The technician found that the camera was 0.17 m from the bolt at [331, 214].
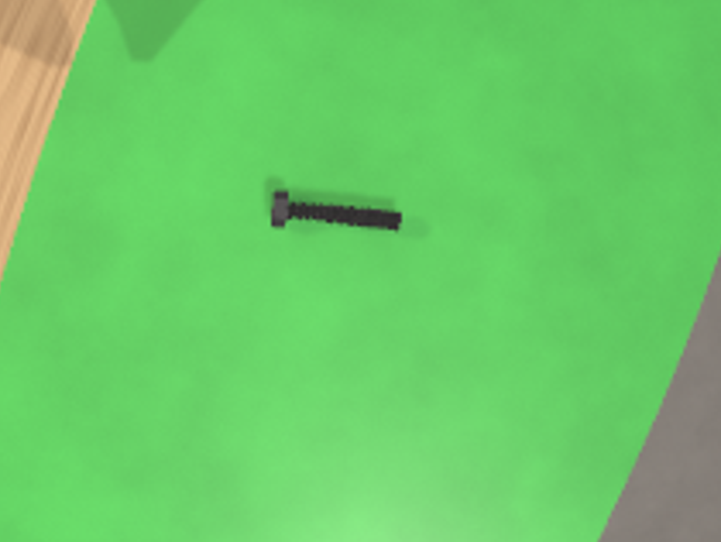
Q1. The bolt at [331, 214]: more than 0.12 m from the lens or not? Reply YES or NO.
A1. YES

